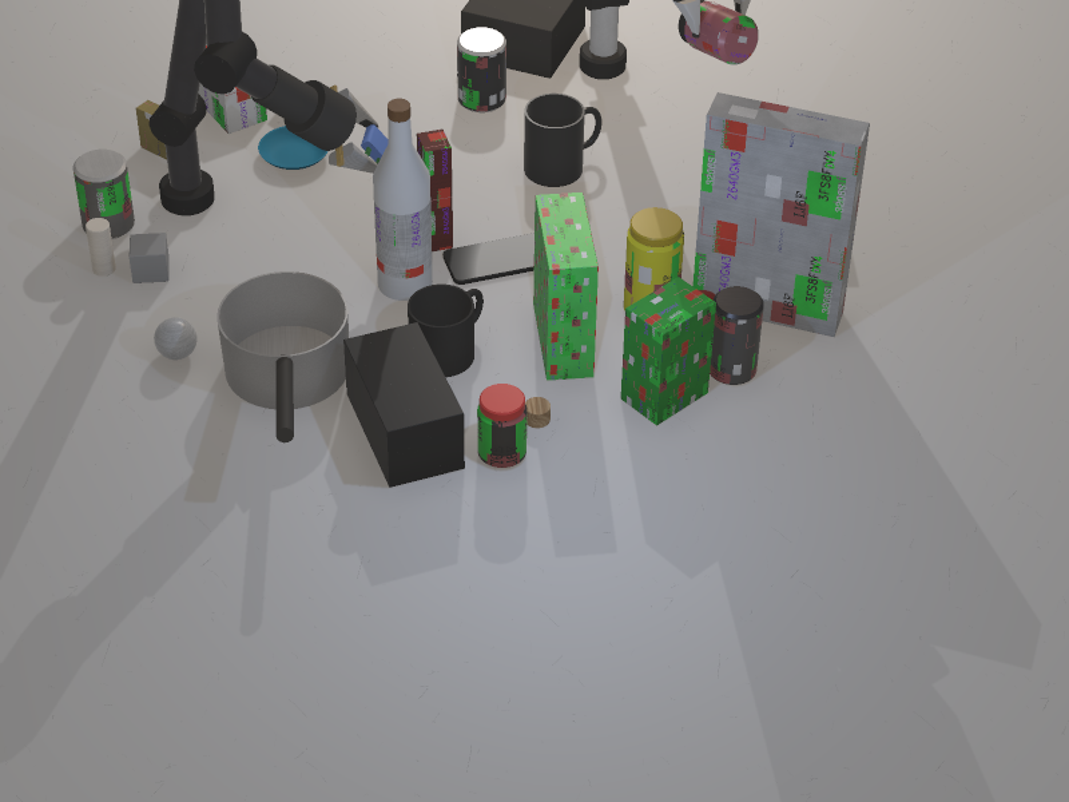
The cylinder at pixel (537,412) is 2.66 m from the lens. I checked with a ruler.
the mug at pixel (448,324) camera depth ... 2.78 m.
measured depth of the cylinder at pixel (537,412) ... 2.66 m.
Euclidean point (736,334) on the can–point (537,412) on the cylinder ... 0.26 m.
